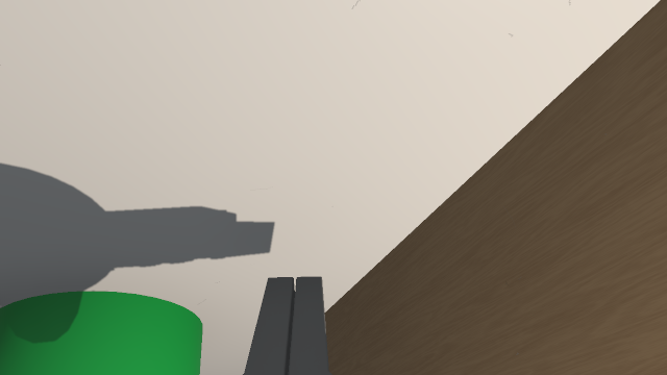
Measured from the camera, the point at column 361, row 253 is 18.2 centimetres away.
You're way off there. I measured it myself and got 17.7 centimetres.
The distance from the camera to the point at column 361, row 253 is 17.7 centimetres.
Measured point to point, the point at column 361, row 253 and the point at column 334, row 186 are 5.2 centimetres apart.
